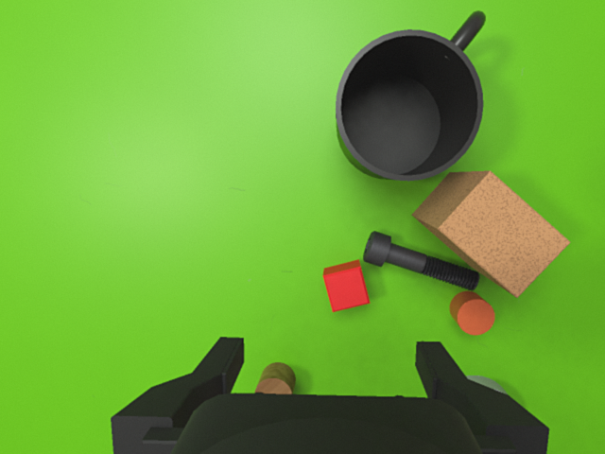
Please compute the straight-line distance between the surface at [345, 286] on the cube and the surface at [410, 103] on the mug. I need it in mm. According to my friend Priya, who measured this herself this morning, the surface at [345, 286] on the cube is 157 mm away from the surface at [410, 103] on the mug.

157 mm

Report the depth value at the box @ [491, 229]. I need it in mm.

248 mm

